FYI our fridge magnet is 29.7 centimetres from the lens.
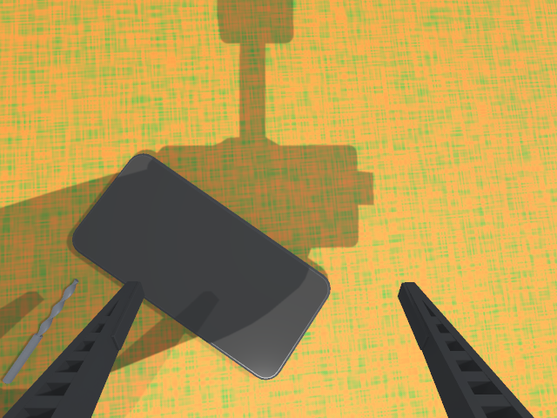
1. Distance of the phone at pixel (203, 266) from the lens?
about 18.3 centimetres
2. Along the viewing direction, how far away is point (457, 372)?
about 7.9 centimetres
